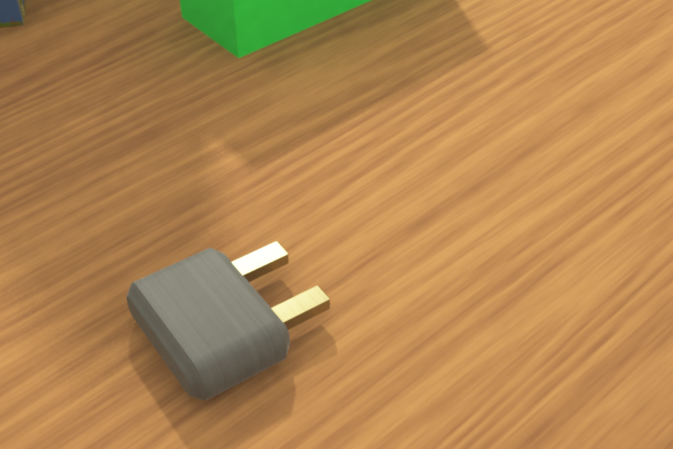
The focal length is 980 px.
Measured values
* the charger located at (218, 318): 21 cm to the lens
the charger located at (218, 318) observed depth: 21 cm
